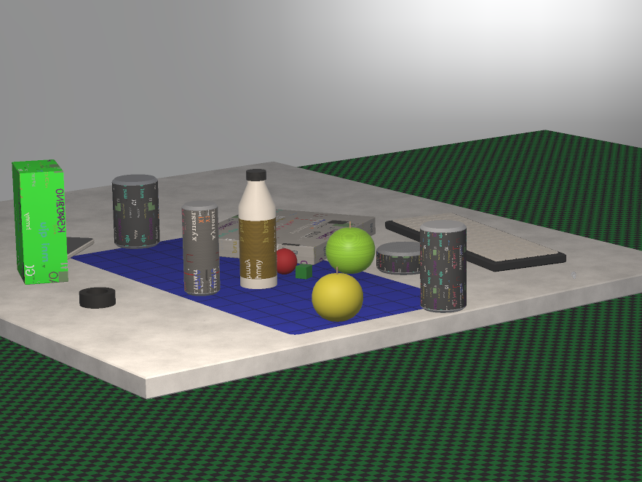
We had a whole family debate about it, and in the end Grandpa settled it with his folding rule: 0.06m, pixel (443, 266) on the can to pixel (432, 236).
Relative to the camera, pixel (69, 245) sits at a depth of 4.58m.
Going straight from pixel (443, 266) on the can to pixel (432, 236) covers 0.06m.
